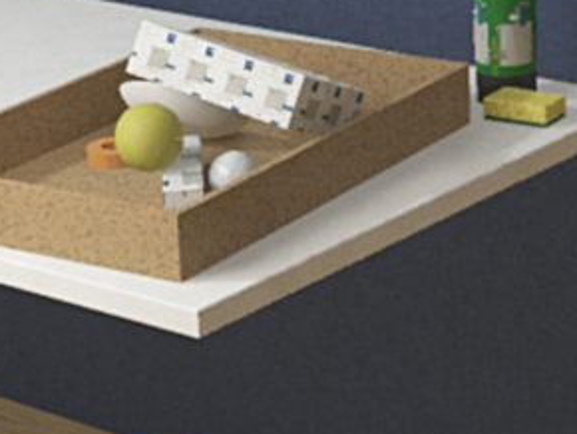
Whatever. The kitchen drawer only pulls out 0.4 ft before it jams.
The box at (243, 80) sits 9.2 ft from the camera.
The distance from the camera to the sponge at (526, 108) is 10 ft.
